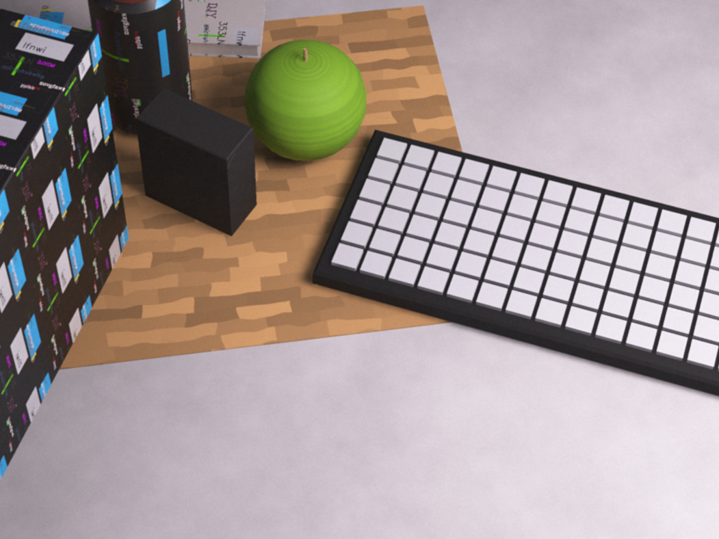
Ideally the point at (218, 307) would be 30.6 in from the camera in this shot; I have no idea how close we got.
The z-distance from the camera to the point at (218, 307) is 39.6 in.
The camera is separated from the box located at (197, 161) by 39.2 in.
